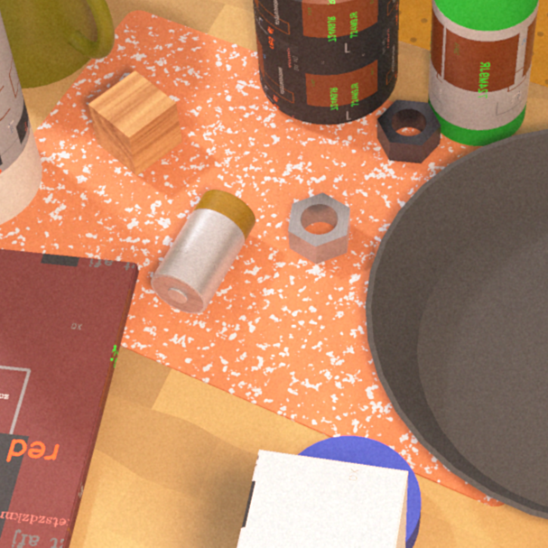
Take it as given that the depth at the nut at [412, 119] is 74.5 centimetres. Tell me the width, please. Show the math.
Depth ≈ 74.5 cm (from the question)
Edge pixels: (376, 128), (439, 134)
Size in the image = √((439 - 376)² + (134 - 128)²) = 63 px
Focal length ≈ 1580 px
True size = depth × size in the image / focal length = 74.5 × 63 / 1580 = 3.0 cm
